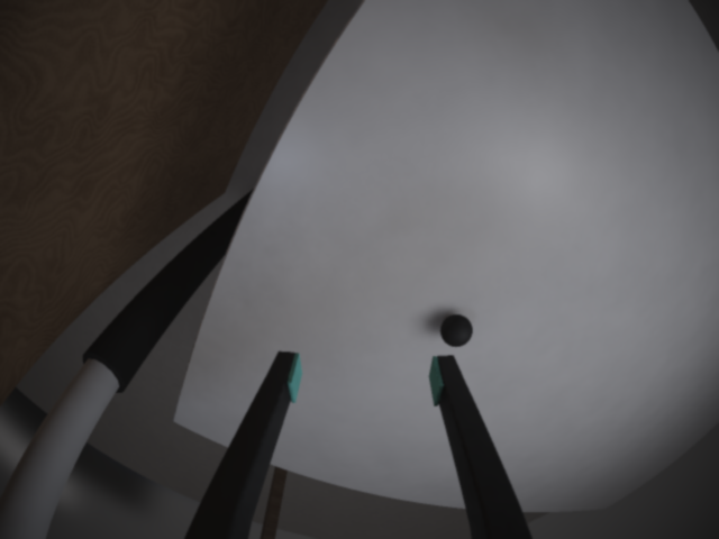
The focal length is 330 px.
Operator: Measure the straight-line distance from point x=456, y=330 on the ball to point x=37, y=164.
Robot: about 50.9 centimetres
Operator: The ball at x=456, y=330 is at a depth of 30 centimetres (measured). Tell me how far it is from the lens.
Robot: 30 centimetres
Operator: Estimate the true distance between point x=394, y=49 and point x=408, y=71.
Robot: about 2 centimetres
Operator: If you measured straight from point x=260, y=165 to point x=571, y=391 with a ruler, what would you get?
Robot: about 120.2 centimetres
